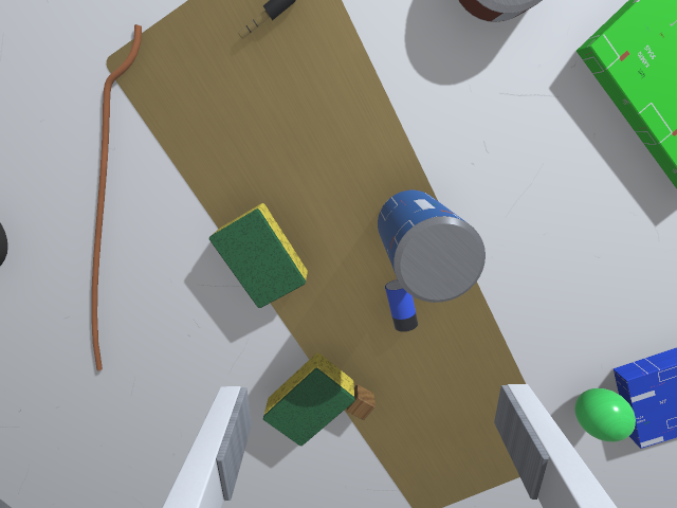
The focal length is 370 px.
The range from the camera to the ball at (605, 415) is 0.403 m.
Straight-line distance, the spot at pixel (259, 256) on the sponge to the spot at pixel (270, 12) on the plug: 0.21 m.
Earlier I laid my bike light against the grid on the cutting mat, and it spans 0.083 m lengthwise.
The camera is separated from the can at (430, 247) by 0.26 m.
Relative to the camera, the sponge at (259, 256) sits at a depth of 0.356 m.
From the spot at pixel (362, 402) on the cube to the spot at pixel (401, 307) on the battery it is 0.127 m.
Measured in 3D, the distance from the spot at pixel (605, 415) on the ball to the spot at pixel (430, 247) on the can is 0.323 m.
